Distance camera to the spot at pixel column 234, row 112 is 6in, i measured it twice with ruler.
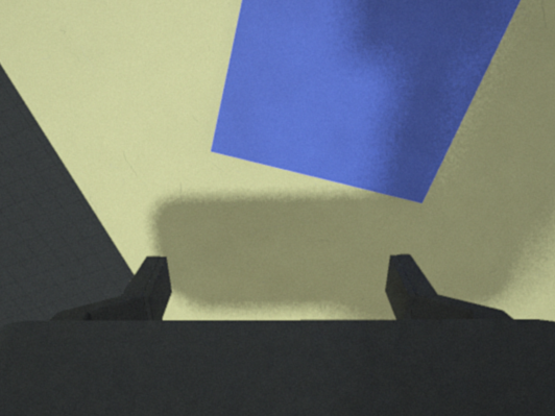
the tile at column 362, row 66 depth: 6in
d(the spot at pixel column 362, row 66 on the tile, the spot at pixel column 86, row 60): 4in
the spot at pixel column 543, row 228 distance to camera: 7in
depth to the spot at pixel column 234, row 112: 6in
